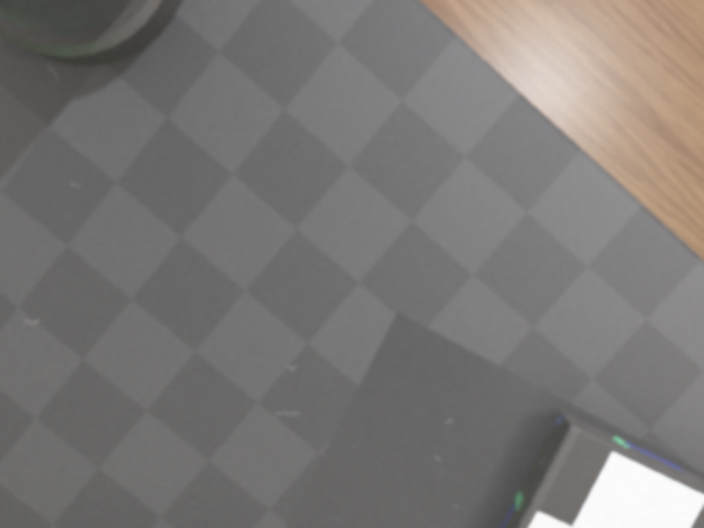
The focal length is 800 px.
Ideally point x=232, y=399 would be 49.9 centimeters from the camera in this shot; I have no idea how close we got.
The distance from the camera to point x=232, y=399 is 35.2 centimeters.
